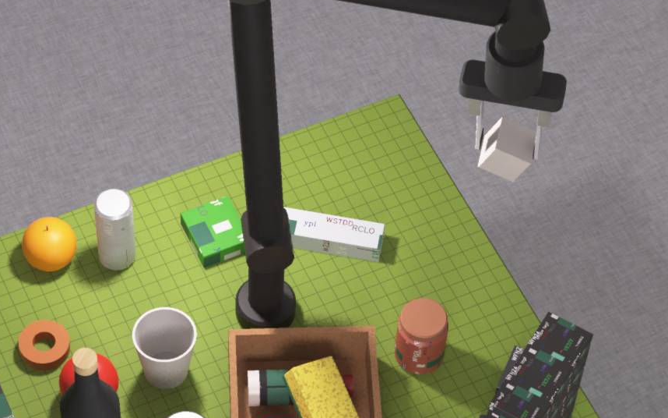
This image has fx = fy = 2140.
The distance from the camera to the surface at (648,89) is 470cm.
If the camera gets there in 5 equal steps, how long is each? Going by the figure you gave, it's 94cm.
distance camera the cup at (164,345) It's 336cm away.
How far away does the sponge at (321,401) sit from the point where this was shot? 323cm.
